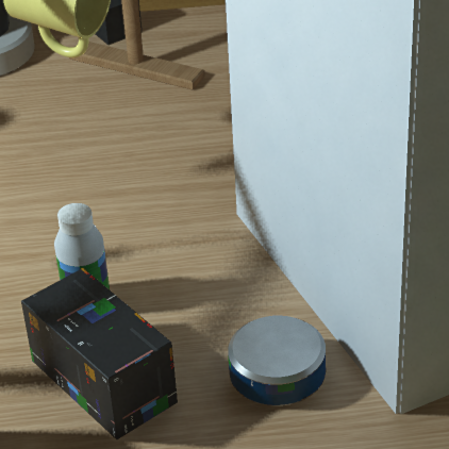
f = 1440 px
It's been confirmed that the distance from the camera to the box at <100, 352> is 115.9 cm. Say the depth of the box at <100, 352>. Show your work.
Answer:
Distance from the camera = 115.9 cm (from the question)
There's nothing to calculate: the depth is 115.9 cm.
